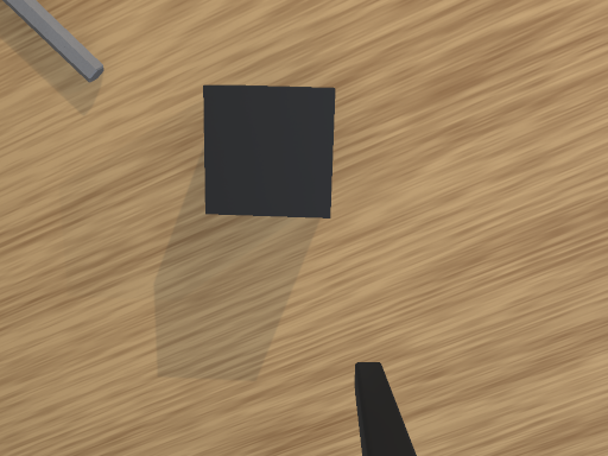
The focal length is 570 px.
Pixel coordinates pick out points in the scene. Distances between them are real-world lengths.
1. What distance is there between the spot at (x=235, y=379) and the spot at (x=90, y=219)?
4 in
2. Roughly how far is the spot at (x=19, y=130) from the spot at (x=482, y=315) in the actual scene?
8.9 in
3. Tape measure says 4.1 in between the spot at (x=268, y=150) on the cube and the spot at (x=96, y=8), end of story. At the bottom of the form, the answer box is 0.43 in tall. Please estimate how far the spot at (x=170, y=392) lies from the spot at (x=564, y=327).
7.5 in
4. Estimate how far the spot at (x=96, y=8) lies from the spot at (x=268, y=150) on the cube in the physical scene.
4.1 in
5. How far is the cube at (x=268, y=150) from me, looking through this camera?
8.1 in
